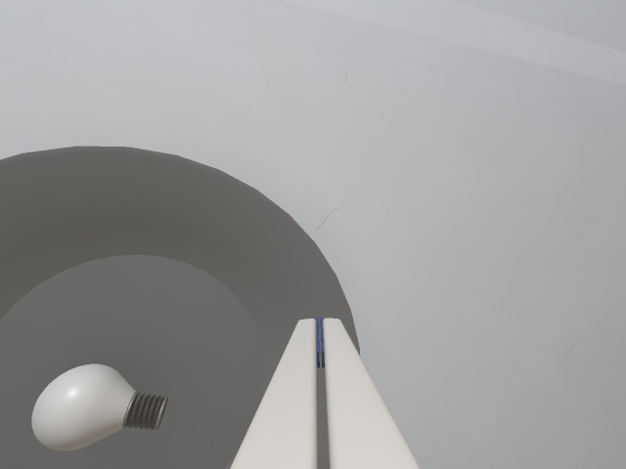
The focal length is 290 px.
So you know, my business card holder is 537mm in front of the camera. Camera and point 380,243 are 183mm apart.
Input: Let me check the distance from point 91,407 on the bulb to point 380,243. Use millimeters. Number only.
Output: 159
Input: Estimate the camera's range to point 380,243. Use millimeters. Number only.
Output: 183
